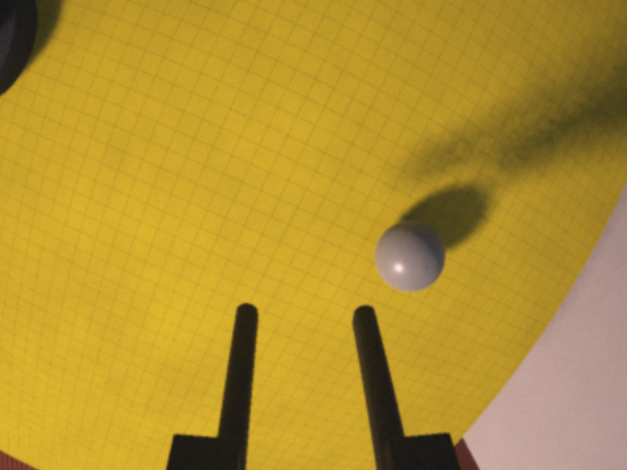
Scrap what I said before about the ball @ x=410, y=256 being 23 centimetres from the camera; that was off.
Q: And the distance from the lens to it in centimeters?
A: 20.4 centimetres
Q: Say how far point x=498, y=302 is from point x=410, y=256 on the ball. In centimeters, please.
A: 10.9 centimetres
